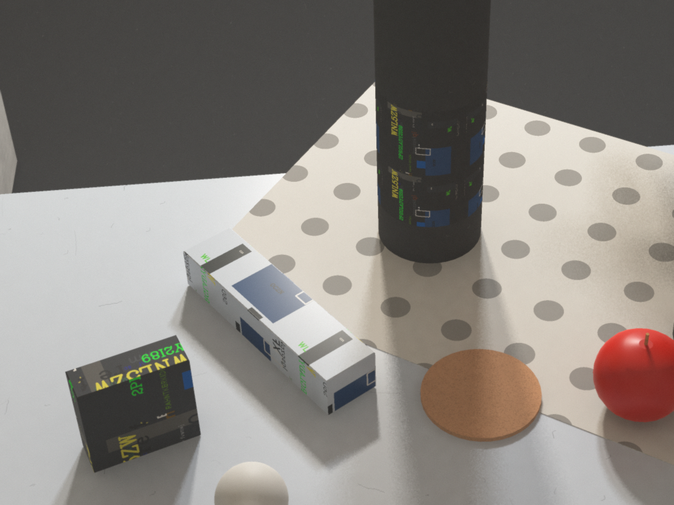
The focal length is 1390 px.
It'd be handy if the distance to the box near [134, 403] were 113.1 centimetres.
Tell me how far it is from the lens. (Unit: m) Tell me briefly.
0.974m from the camera.

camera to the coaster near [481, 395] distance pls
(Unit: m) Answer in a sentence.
I'd say 1.038m.

